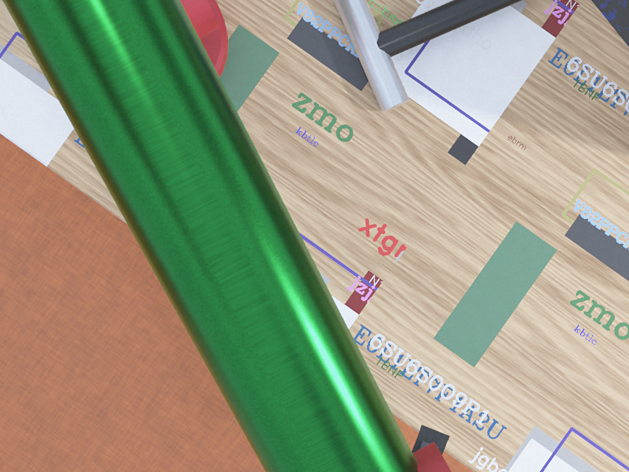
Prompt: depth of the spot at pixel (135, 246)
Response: About 1958 mm.

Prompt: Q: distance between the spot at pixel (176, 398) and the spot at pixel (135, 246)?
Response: About 251 mm.

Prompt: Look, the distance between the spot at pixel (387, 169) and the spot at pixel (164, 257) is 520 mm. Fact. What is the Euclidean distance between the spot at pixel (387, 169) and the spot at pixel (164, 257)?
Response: 520 mm.

